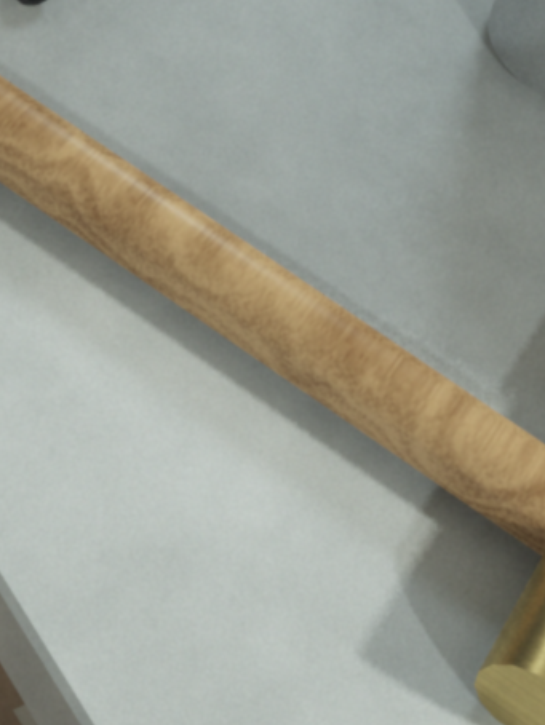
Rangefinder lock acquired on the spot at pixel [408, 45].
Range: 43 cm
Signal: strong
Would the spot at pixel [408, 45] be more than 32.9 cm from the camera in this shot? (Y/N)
Y
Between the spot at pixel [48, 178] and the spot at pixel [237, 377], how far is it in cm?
I get 5.7 cm.
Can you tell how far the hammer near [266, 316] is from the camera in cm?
34.7 cm.
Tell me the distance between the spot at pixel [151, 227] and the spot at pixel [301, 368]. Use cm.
4.2 cm
